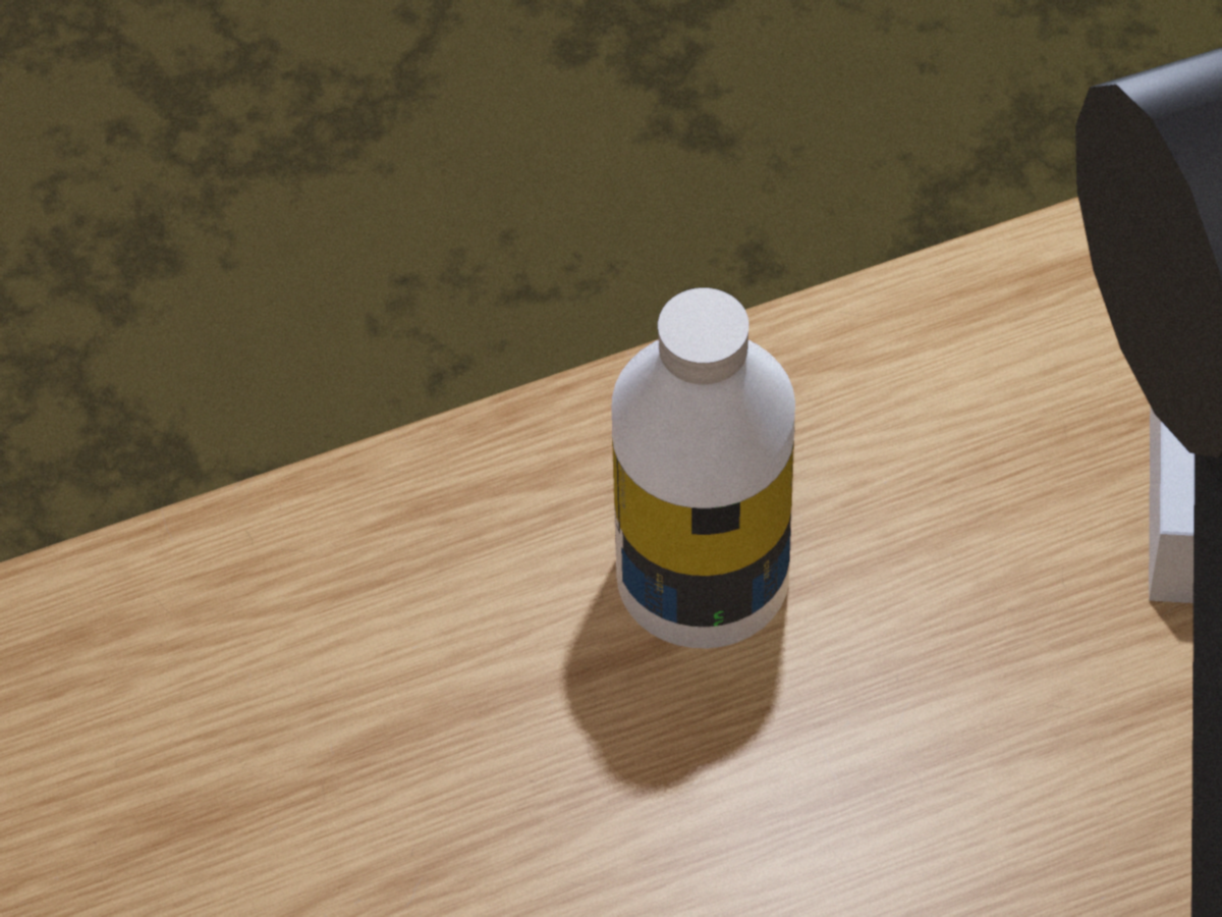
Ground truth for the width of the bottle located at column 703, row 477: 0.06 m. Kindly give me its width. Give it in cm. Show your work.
Actual span = 6.0 cm (given)
Answer: 6.0 cm
